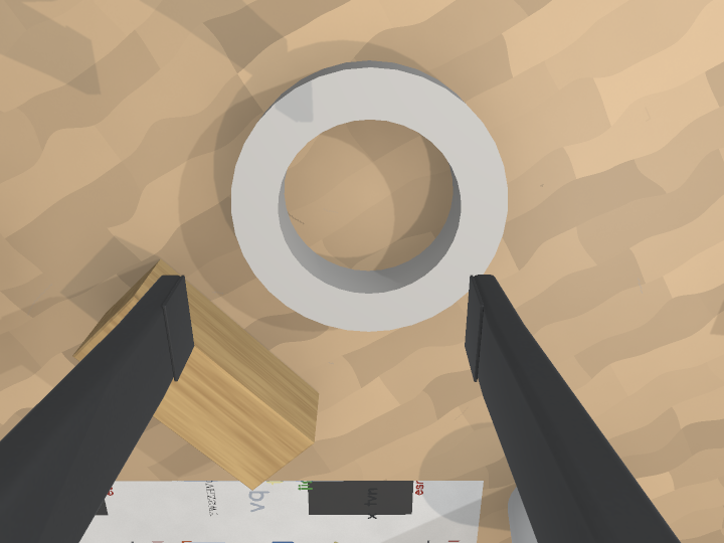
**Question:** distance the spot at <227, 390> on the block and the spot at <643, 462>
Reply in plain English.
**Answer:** Around 23.4 cm, point to point.

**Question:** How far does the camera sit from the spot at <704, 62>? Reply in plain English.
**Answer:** Roughly 25.5 cm from the viewpoint.

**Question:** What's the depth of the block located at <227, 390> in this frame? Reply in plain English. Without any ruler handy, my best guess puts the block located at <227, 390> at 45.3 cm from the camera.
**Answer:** I'd say 27.3 cm.

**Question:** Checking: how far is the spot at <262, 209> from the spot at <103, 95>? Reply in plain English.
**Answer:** Close to 8.3 cm.

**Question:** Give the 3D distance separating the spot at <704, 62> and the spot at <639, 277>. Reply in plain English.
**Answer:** 9.8 cm or so.

